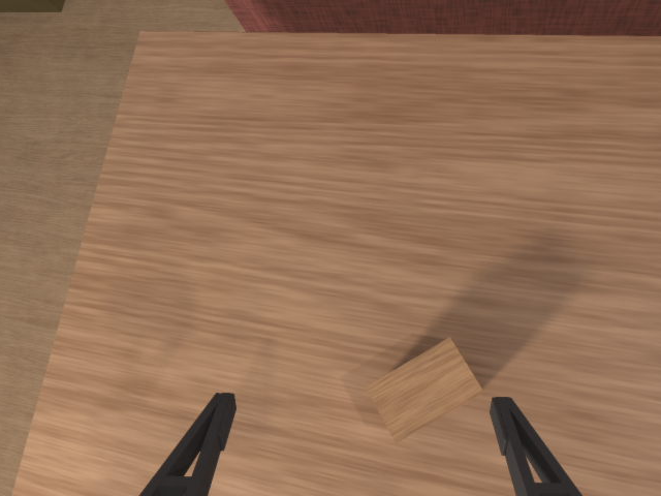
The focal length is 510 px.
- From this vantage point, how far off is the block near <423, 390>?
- It's about 38 centimetres away.
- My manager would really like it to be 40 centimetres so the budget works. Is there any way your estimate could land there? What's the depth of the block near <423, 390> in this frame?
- Roughly 38 centimetres.
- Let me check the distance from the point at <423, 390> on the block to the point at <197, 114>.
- Around 38.3 centimetres.
